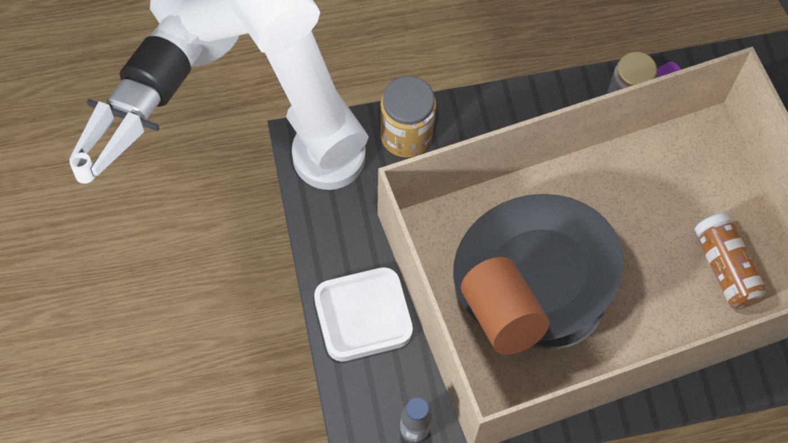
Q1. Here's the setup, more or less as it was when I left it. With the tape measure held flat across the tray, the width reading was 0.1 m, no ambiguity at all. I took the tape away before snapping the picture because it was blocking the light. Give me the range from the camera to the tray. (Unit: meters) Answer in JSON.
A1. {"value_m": 1.59}

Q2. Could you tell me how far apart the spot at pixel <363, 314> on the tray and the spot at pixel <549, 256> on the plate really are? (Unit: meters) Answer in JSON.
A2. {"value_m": 0.22}

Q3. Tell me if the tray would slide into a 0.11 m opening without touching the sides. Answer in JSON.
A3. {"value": true}

